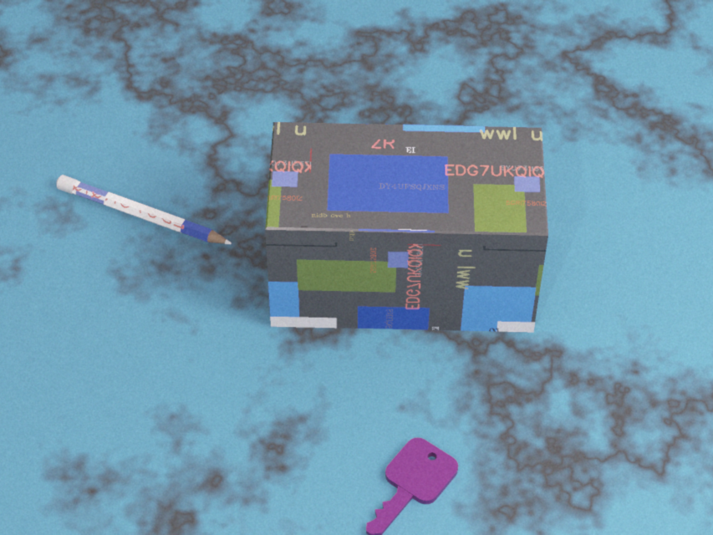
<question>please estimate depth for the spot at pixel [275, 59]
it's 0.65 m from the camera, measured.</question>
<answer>0.65 m.</answer>
